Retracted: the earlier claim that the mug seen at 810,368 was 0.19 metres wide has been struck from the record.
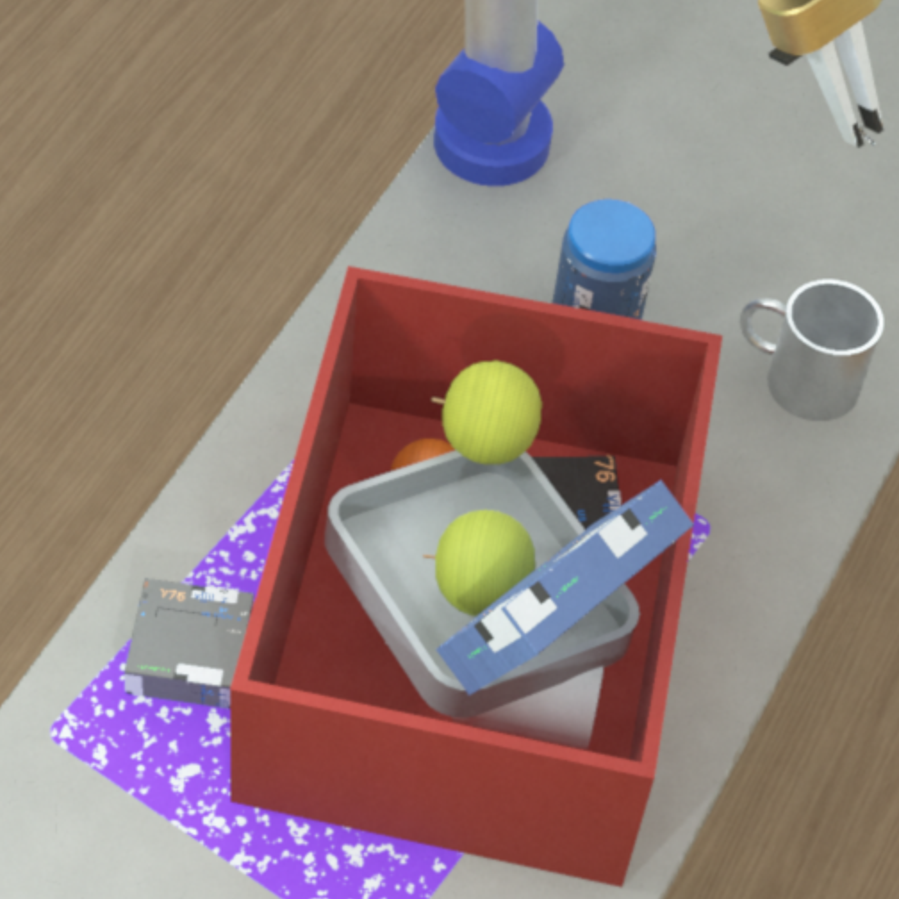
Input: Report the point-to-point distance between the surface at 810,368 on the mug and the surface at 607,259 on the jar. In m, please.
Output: Around 0.19 metres.
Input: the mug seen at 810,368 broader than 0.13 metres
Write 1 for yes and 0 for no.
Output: 0
